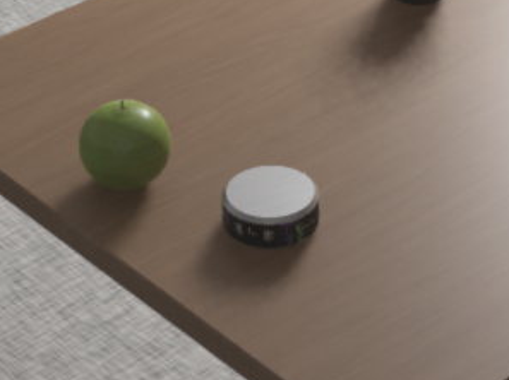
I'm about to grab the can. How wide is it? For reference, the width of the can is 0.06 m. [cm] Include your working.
Real size: about 6.0 cm (from the question)
No estimate is needed, so the answer is 6.0 cm.
